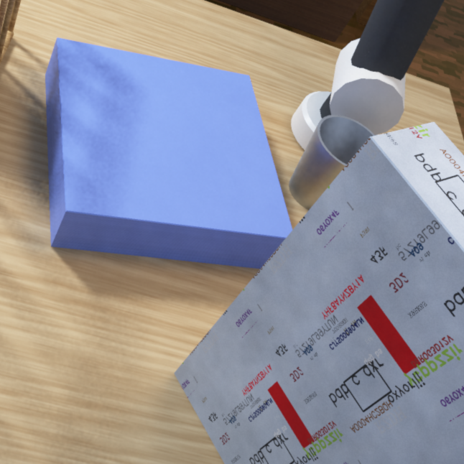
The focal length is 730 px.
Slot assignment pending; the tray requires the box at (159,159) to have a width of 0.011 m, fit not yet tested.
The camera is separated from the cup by 0.754 m.
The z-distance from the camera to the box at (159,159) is 0.7 m.
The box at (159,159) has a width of 0.23 m.
